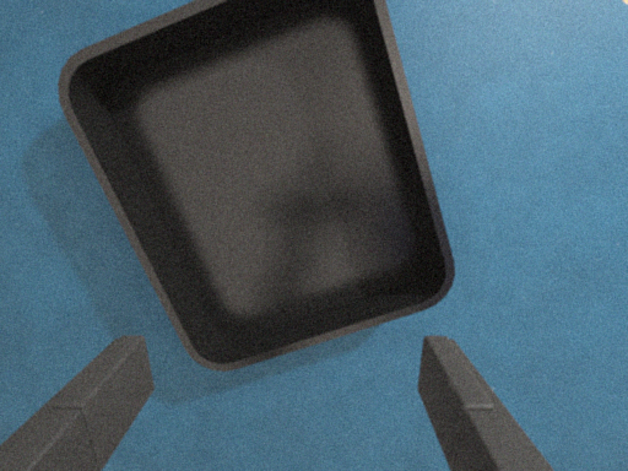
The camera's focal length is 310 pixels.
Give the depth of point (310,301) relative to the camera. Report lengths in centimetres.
27 cm
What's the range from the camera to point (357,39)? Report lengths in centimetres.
22.1 cm
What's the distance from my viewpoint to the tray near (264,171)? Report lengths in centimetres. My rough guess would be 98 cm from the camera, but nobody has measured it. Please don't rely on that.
24.4 cm
